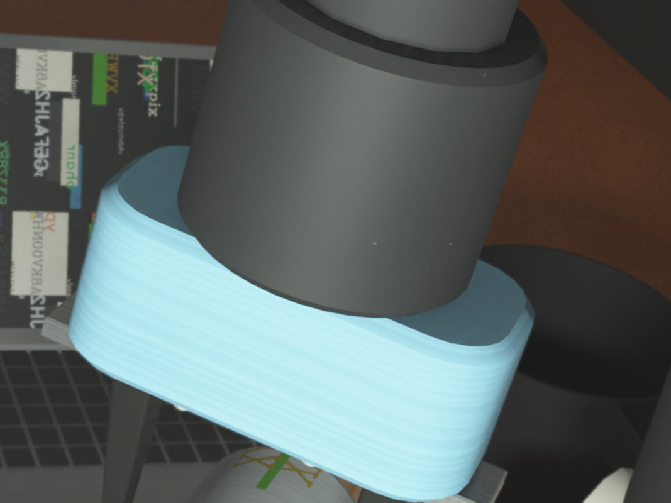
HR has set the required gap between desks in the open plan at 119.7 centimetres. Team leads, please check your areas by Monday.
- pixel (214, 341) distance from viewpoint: 46.7 centimetres
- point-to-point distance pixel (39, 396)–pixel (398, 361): 73.4 centimetres
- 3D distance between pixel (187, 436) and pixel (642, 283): 31.6 centimetres
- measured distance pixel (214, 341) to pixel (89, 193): 76.2 centimetres
